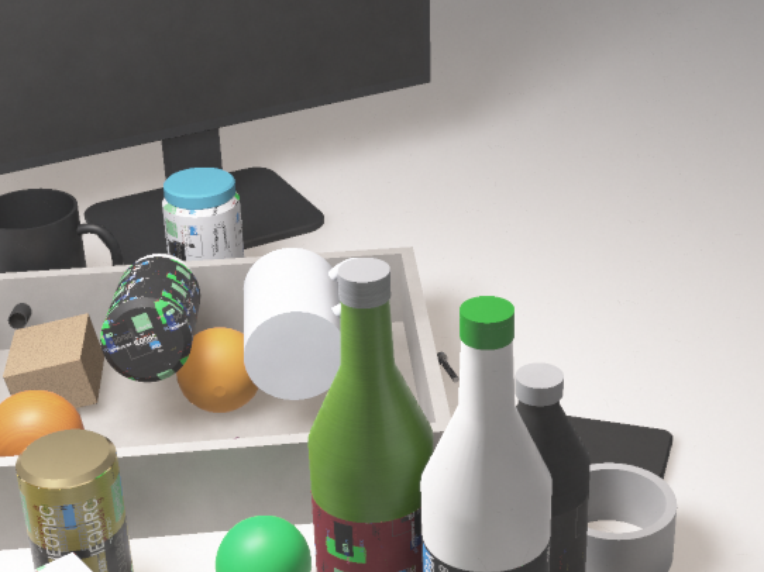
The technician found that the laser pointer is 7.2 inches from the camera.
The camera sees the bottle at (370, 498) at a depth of 34.2 inches.
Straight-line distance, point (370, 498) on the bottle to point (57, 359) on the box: 17.9 inches.
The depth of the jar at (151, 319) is 45.4 inches.
